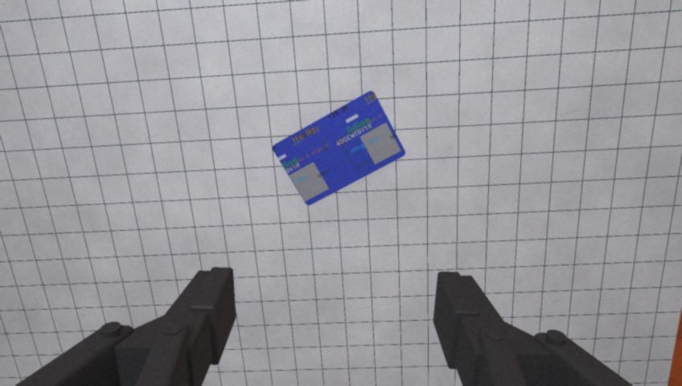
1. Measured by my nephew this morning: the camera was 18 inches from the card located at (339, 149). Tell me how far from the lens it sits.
The stated value is 18 inches.
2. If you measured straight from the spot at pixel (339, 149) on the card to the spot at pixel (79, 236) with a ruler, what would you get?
11.9 inches
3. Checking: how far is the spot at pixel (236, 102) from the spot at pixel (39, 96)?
Straight line: 7.8 inches.
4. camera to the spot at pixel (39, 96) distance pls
It's 17.9 inches away.
